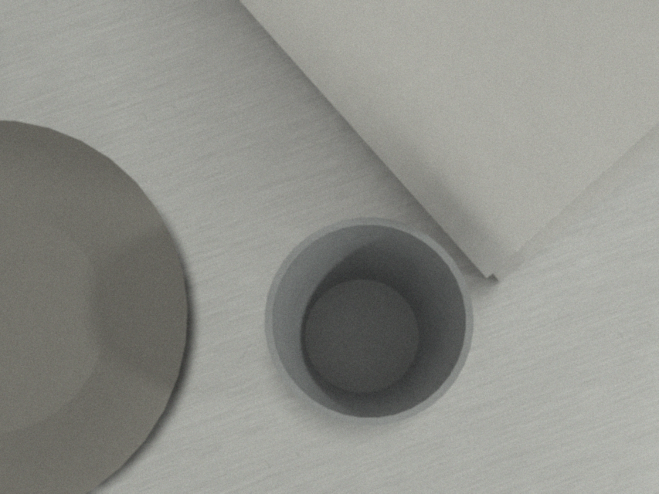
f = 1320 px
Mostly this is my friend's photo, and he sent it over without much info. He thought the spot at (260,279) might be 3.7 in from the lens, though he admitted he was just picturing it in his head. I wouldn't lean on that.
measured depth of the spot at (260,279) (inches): 23.6
